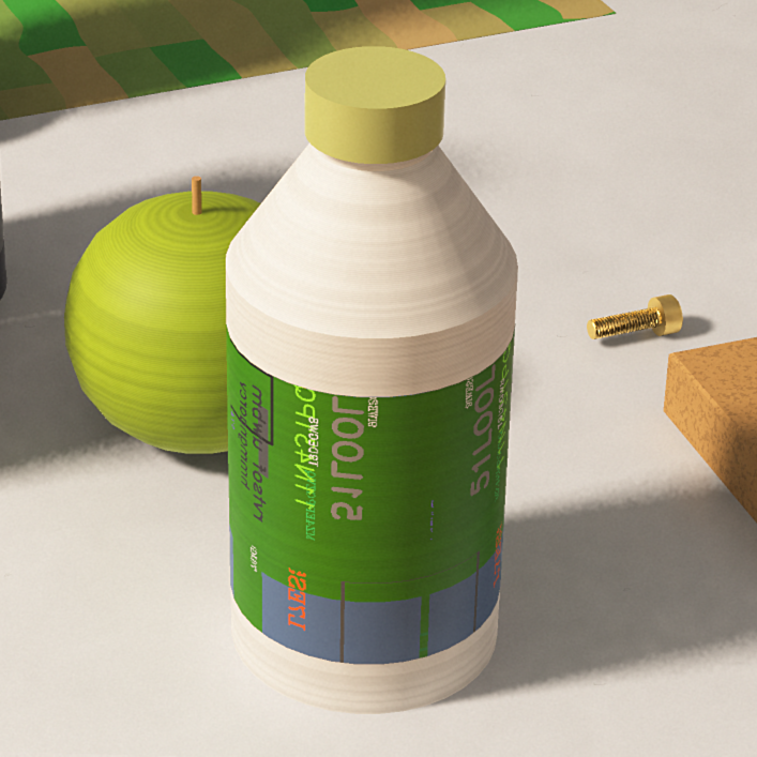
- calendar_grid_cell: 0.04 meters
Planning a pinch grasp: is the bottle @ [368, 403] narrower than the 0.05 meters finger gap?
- nope
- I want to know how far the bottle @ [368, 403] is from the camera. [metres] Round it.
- Roughly 0.53 meters.
